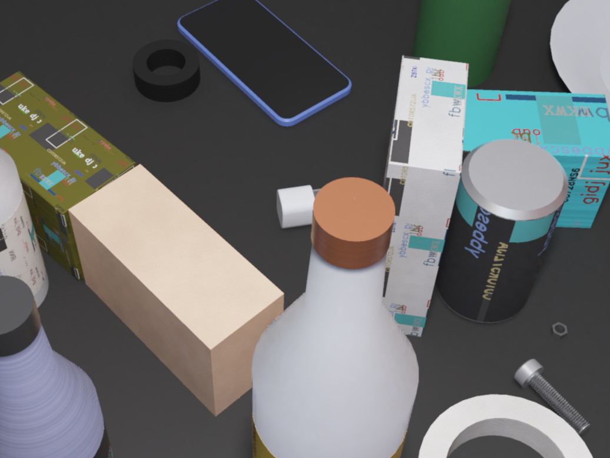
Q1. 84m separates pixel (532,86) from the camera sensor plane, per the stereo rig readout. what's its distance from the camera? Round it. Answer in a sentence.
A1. It looks closer to 0.84m, so I'd double-check that 84m.

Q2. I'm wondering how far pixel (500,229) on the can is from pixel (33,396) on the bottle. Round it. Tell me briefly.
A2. Around 0.3m, point to point.

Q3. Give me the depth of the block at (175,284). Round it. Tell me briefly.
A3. Maybe 0.6m.

